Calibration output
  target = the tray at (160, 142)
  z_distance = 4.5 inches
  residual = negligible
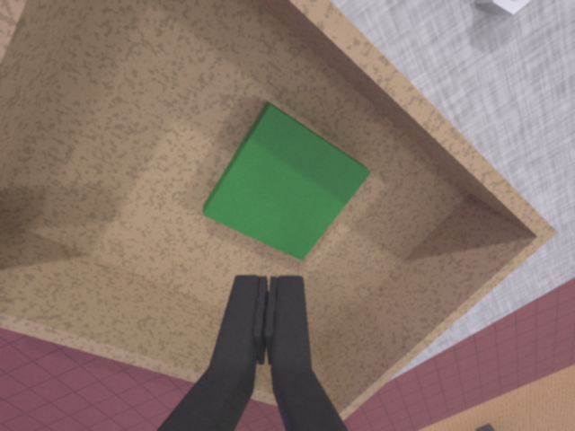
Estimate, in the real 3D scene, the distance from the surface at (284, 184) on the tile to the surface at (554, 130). roughly 4.7 inches
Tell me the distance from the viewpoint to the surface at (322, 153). roughly 4.7 inches
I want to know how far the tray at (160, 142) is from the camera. 4.5 inches
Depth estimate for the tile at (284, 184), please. roughly 4.8 inches
